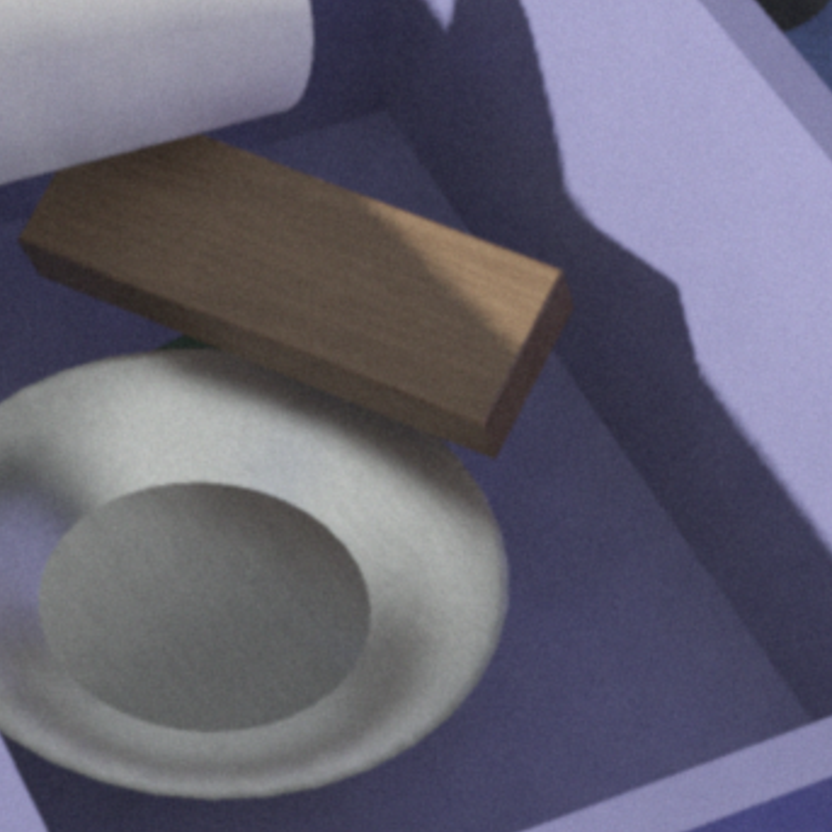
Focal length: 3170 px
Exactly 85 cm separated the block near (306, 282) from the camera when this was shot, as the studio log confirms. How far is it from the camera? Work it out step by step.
Depth = 85.0 cm (given)
No estimate is needed, so the answer is 85.0 cm.
